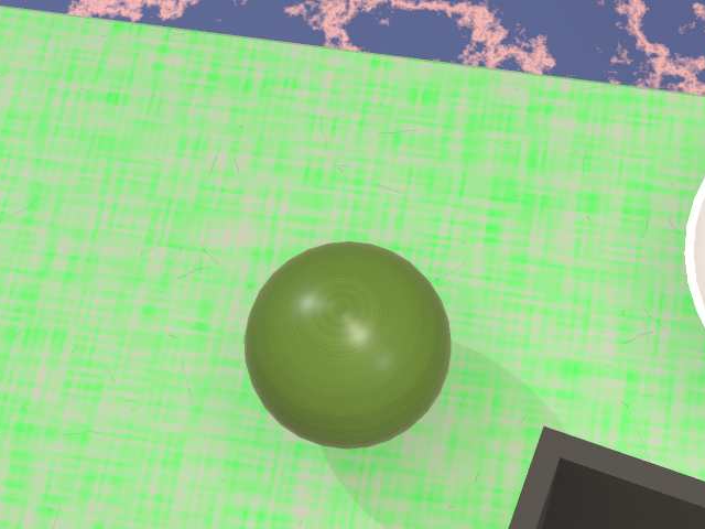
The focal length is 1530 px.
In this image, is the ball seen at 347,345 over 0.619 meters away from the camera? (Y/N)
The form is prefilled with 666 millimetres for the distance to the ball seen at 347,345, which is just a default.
N.

